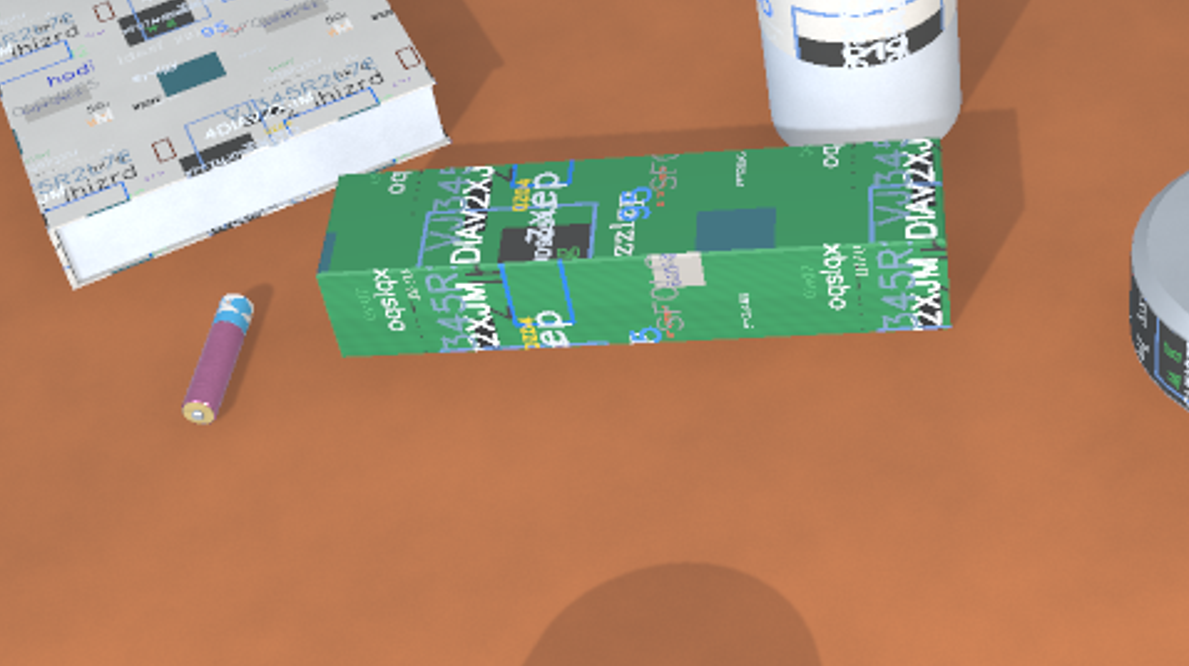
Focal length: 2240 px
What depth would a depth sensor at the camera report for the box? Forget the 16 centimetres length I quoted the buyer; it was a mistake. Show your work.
True span ≈ 17.8 cm
Endpoints: (319, 268), (944, 232)
Span in the image = √((944 − 319)² + (268 − 232)²) = 626 px
Distance = focal length × true span ÷ span in the image = 2240 × 17.8 ÷ 626 = 63.7 cm
